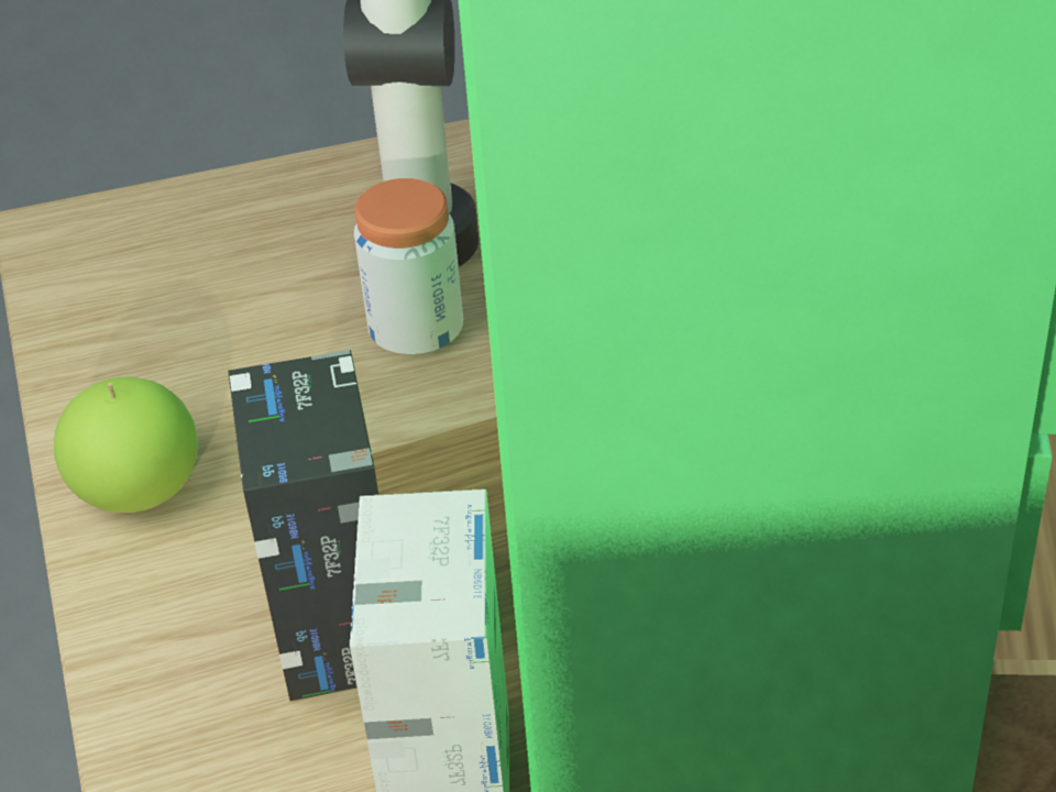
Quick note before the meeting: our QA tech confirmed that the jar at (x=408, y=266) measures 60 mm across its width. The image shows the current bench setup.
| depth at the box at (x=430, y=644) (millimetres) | 842 |
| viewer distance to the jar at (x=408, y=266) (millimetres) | 1183 |
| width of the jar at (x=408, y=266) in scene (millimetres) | 60 |
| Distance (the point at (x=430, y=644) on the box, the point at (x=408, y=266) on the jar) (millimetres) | 395 |
